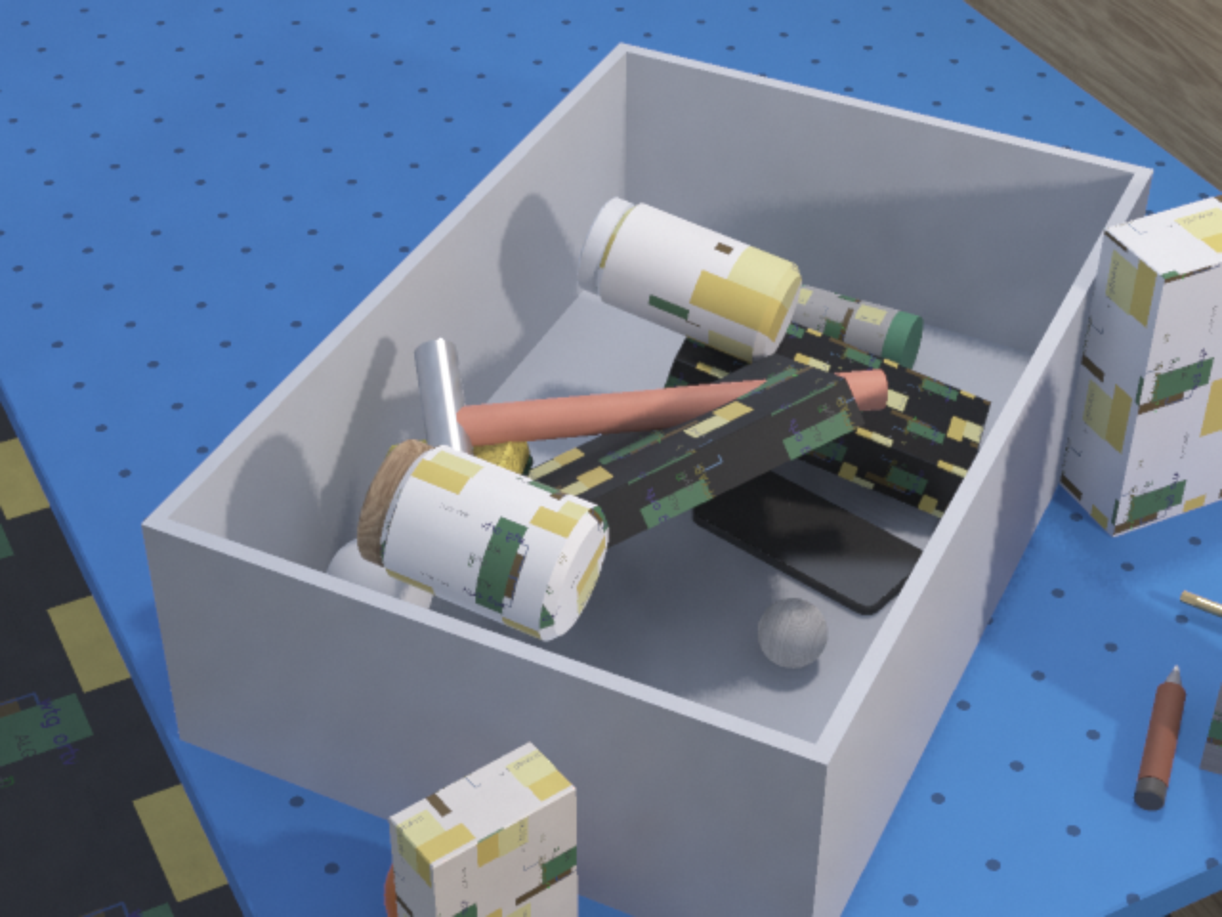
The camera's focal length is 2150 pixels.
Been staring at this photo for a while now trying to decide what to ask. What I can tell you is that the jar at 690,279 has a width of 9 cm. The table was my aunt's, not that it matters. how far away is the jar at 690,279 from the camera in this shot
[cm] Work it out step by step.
Physical size = 9.0 cm (from the question)
Edges: (668, 328), (707, 230)
Size in the image = sqrt((707 - 668)^2 + (328 - 230)^2) = 105 px
Distance from the camera = focal length * physical size / size in the image = 2150 * 9.0 / 105 = 184.3 cm
